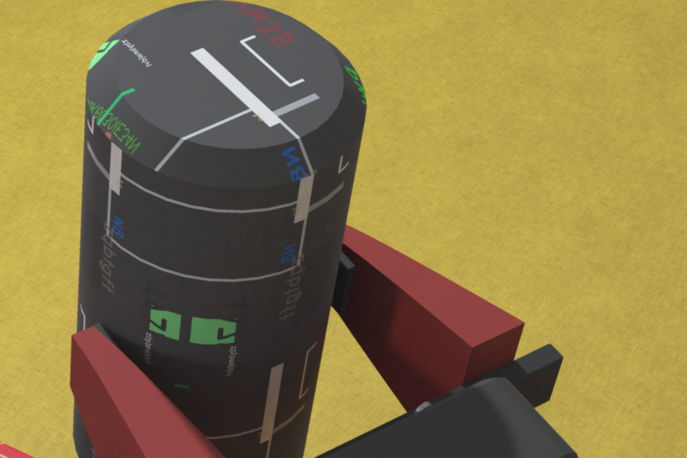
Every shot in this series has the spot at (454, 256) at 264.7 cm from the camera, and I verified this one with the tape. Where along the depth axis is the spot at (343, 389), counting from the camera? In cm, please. That's 248.7 cm.
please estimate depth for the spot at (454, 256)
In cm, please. According to the information above, 264.7 cm.
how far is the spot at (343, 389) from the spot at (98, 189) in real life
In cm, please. It comes to 196.9 cm.
